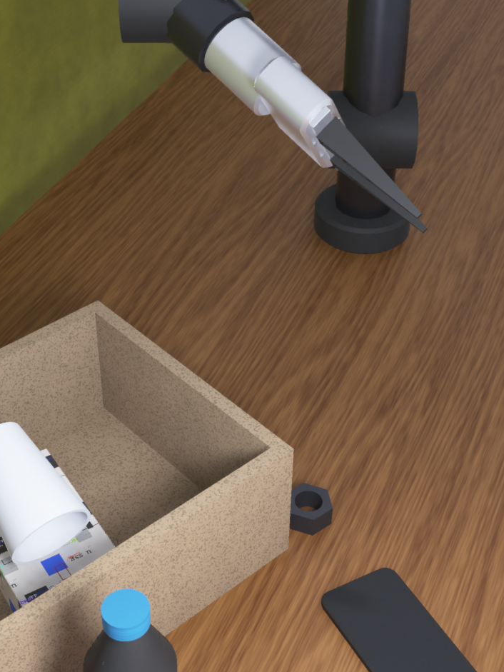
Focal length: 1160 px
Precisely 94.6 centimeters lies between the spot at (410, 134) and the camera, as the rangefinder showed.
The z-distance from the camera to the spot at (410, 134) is 94.6 centimeters.
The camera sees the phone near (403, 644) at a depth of 68.5 centimeters.
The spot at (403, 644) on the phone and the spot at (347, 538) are 9.2 centimeters apart.
